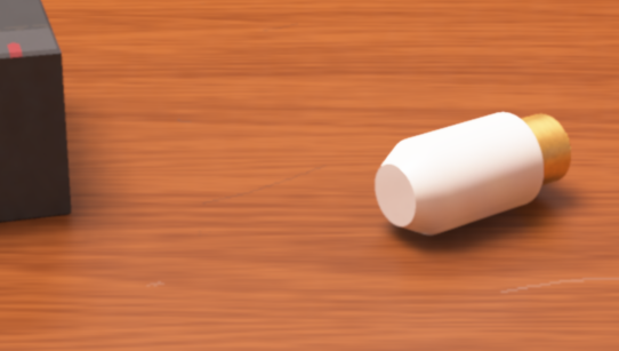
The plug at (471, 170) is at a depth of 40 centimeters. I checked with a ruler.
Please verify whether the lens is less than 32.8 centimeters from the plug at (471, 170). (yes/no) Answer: No.
